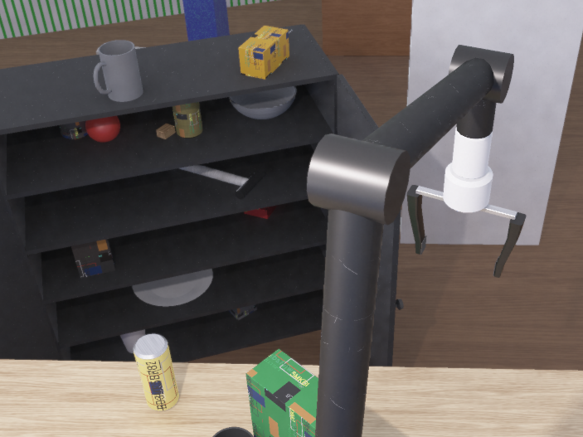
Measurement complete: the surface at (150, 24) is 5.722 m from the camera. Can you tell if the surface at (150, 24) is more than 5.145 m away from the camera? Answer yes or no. yes
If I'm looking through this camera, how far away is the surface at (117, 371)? The camera is 1.845 m from the surface at (117, 371).
